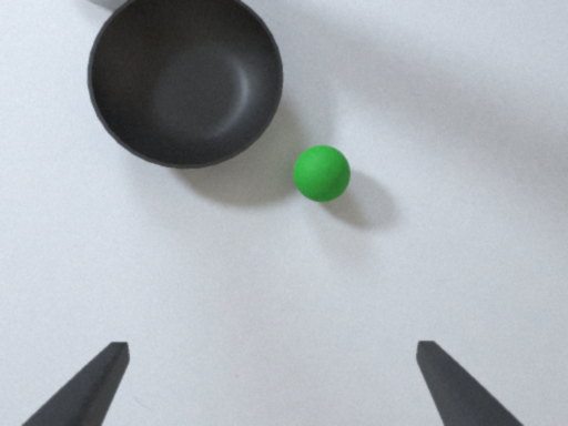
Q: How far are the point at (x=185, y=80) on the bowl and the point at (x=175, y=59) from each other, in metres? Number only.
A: 0.019
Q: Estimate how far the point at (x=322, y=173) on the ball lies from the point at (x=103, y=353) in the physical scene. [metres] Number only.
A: 0.218
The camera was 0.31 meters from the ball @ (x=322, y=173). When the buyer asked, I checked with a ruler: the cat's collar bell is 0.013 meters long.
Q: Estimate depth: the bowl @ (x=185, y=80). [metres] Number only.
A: 0.349
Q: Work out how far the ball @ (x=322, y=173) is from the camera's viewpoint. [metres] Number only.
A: 0.31
